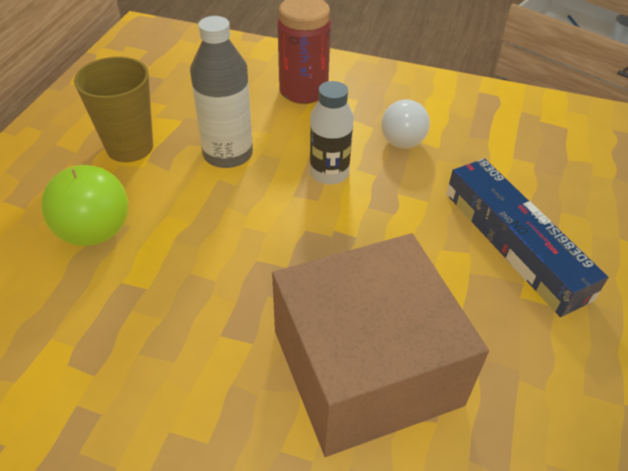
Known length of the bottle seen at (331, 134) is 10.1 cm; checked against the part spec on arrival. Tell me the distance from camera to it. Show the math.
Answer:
True size ~ 10.1 cm (given)
Edges: (327, 184), (334, 81)
Size in pixels = sqrt((334 - 327)**2 + (184 - 81)**2) = 103 px
Focal length ~ 610 px
Distance = focal length * true size / size in pixels = 610 * 10.1 / 103 = 59.8 cm
